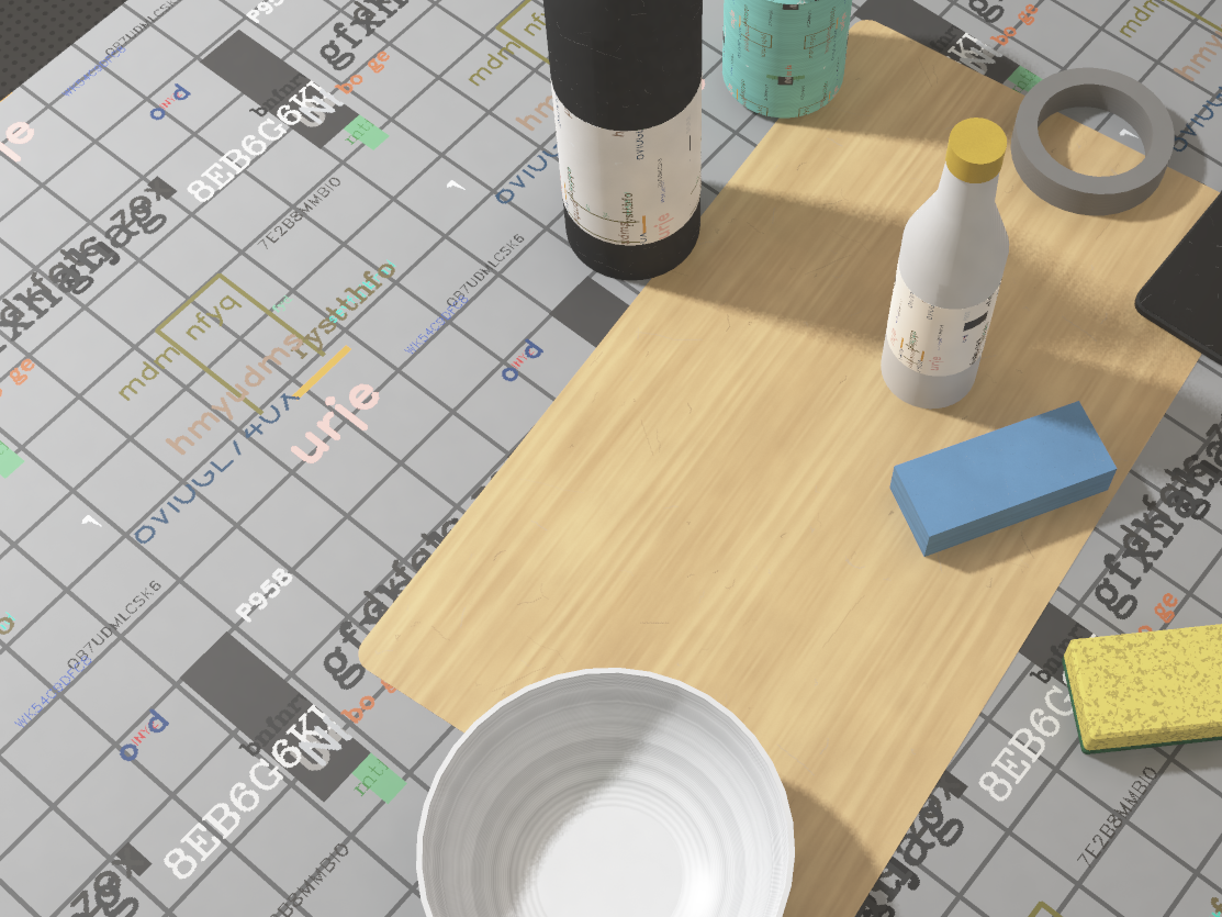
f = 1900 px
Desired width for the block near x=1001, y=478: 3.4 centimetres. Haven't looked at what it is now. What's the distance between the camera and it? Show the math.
Real size ≈ 5.6 cm
Opposite edges: (987, 433), (1019, 522)
Size in the image = √((1019 - 987)² + (522 - 433)²) = 95 px
Distance = focal length × real size / size in the image = 1900 × 5.6 / 95 = 112.0 cm
